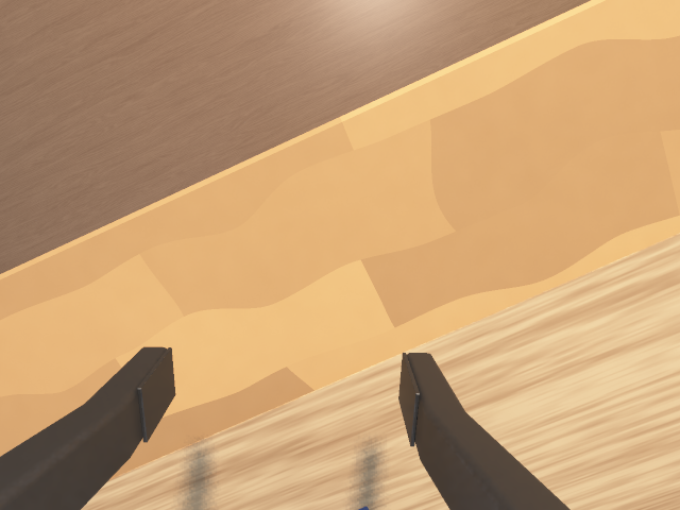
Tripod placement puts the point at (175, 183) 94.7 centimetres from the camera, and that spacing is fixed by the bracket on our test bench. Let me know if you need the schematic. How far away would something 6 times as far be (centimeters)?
568.2 centimetres

